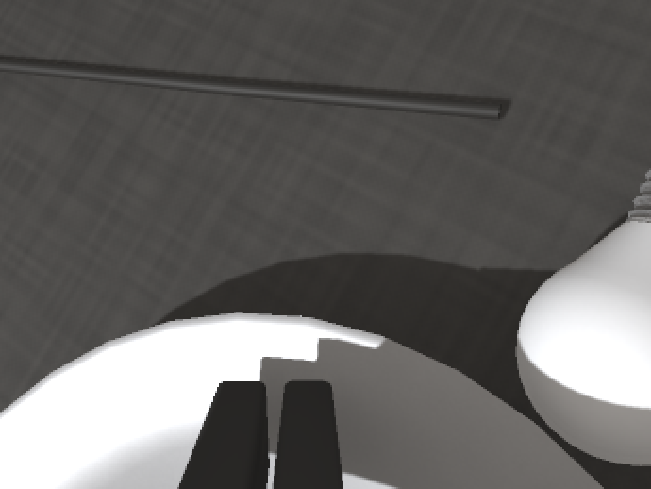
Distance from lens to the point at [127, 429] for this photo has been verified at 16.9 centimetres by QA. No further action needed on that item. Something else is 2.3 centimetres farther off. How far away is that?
19.2 centimetres.
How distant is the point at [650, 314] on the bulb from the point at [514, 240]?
5.6 centimetres.
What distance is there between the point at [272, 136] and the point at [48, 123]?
9 centimetres.
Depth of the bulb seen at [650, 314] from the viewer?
11.3 centimetres.
